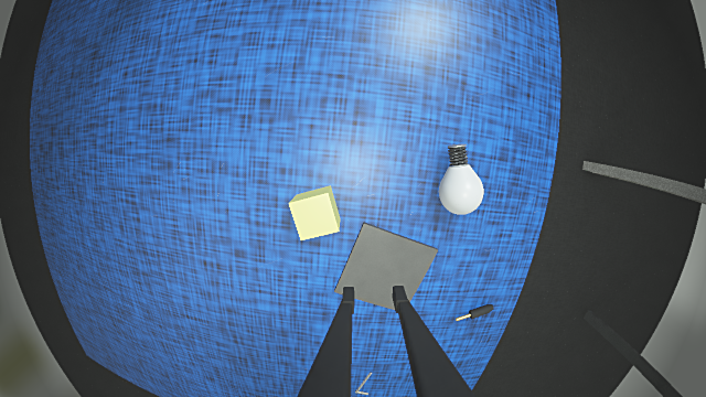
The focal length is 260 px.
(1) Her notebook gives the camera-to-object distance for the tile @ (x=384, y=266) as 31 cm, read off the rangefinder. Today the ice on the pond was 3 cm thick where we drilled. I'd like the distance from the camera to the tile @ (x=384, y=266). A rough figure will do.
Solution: 31 cm
